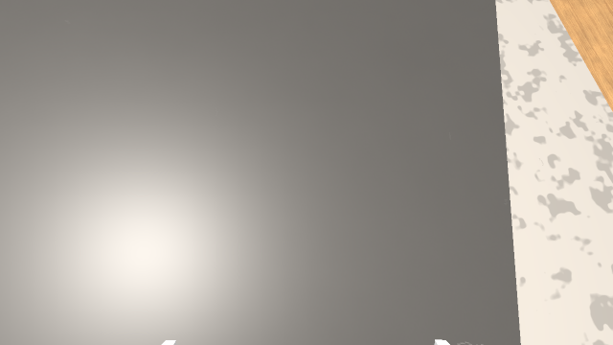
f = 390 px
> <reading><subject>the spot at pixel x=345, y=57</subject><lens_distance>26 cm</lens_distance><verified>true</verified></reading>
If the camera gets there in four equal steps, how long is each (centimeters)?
6.5 cm.
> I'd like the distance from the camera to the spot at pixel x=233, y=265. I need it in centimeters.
20.5 cm.
